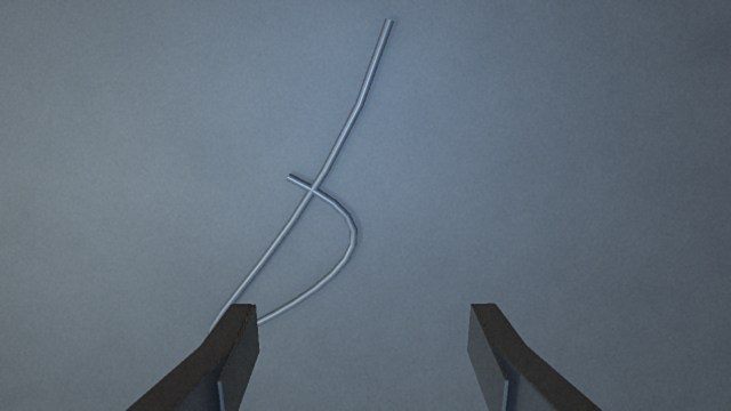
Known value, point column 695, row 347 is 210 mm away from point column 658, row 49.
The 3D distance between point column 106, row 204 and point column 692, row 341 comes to 410 mm.
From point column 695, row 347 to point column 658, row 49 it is 210 mm.
